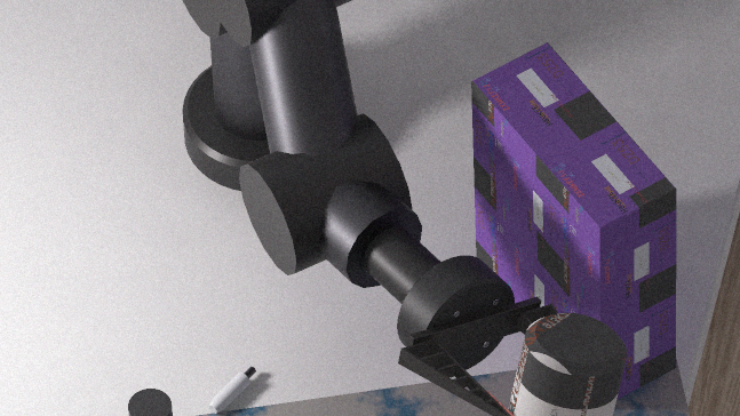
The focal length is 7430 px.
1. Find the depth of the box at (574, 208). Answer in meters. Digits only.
5.12
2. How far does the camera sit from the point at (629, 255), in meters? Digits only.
5.14
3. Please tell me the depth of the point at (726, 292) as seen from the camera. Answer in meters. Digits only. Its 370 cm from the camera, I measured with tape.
3.7
